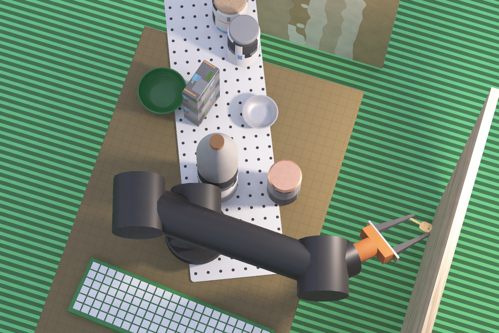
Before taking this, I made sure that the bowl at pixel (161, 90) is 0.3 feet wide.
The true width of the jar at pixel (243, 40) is 0.2 feet.
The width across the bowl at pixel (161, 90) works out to 0.3 feet.
